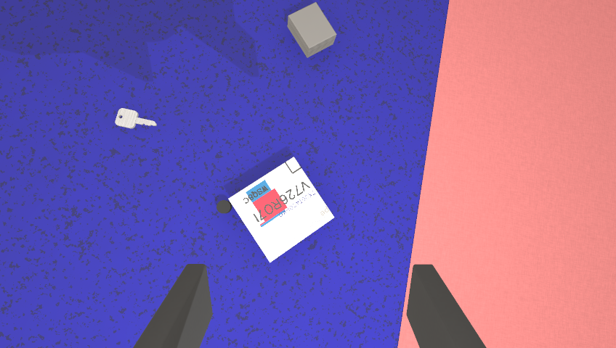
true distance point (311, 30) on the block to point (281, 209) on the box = 217 mm
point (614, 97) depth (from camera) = 1161 mm
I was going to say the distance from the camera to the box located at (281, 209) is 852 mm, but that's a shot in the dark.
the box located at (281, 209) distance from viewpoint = 314 mm
